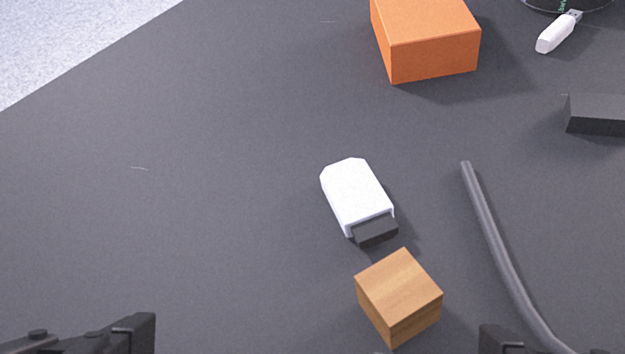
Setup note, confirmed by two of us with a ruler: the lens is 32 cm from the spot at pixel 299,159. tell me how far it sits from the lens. It's 32 cm away.
